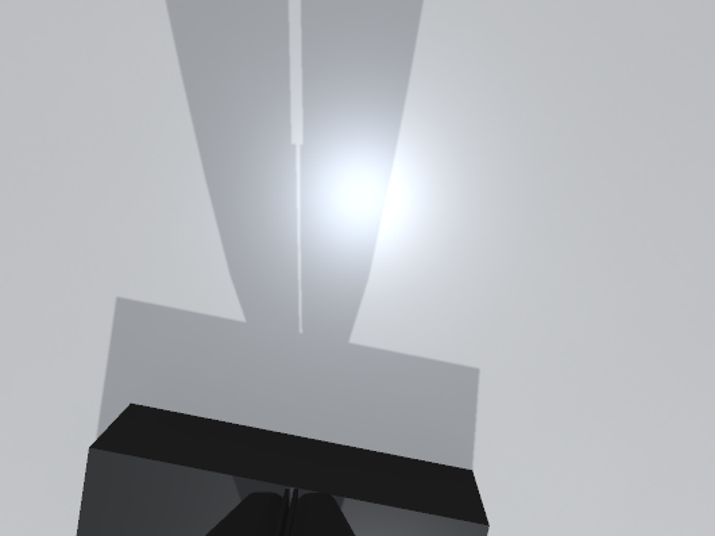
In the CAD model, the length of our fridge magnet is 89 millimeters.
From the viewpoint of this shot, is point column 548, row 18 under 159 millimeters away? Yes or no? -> yes
